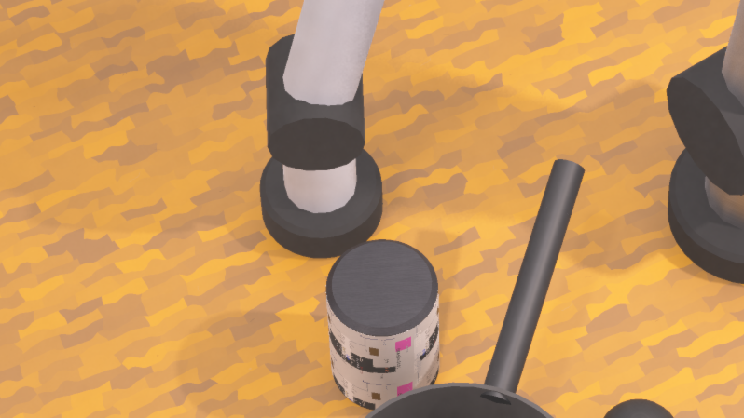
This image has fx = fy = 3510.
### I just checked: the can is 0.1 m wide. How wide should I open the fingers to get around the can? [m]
0.1

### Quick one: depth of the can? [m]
3.14

